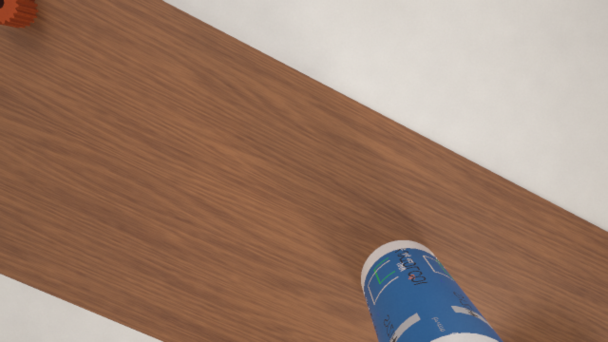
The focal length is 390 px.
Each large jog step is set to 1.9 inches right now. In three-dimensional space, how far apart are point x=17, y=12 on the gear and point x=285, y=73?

6.7 inches

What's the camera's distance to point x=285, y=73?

10.7 inches

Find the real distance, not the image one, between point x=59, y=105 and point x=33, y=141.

1.3 inches

